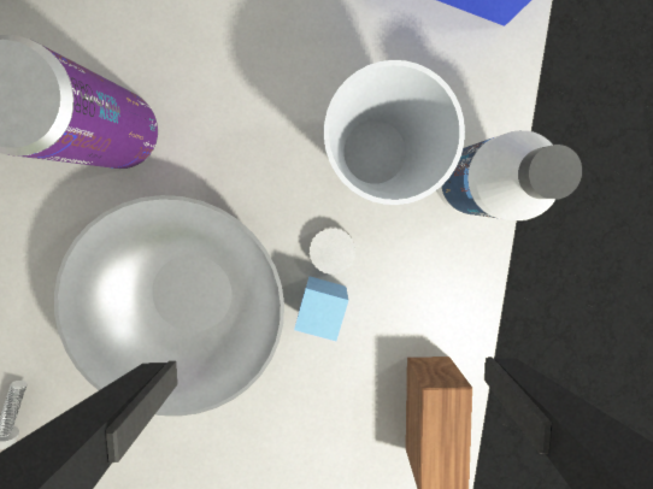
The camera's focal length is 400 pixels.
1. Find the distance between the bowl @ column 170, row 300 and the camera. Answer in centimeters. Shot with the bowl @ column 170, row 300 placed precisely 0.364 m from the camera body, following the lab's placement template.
It's 36.4 centimetres.
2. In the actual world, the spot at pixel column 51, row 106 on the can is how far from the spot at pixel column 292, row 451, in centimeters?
It comes to 33.6 centimetres.
